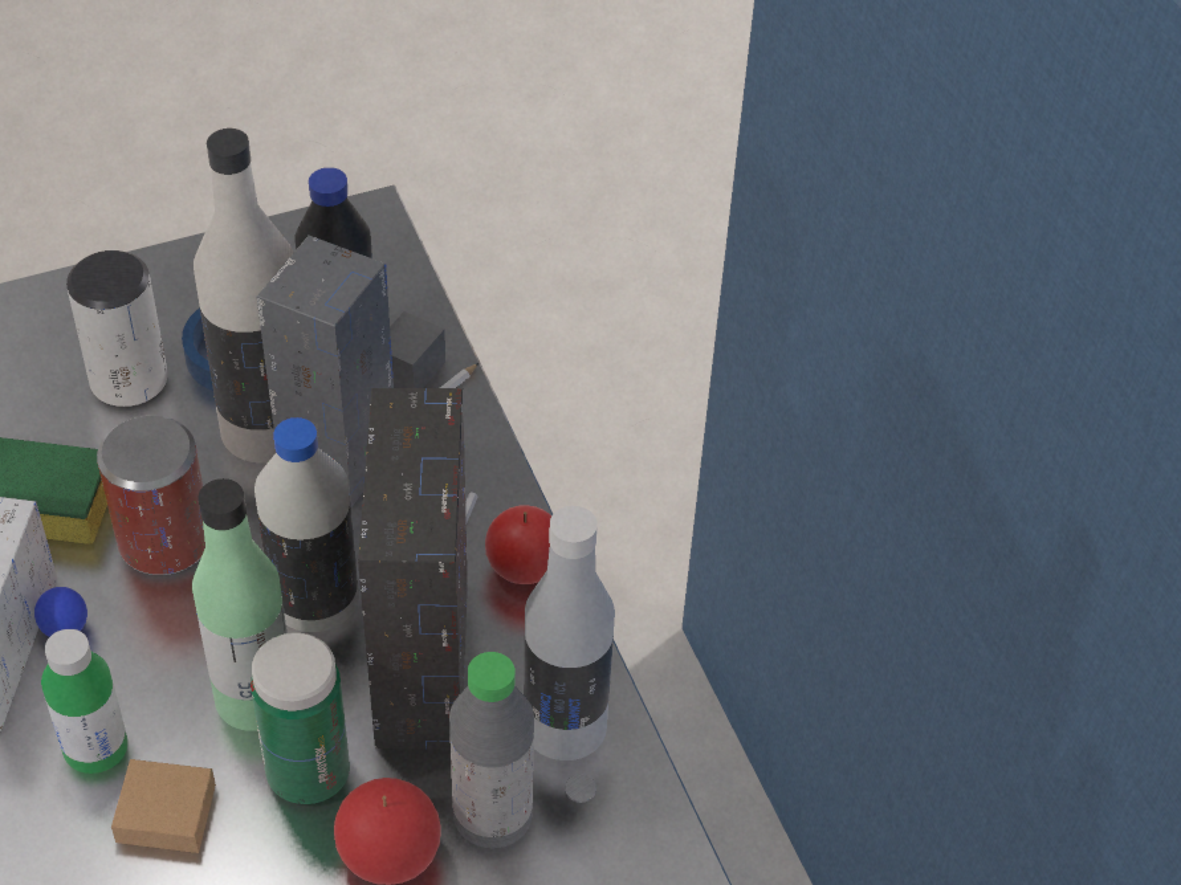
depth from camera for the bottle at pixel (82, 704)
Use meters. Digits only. 1.41
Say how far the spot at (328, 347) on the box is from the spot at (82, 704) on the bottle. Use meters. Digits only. 0.31
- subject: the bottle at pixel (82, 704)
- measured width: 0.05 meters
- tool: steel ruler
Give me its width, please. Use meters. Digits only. 0.05
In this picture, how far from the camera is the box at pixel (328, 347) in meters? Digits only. 1.6
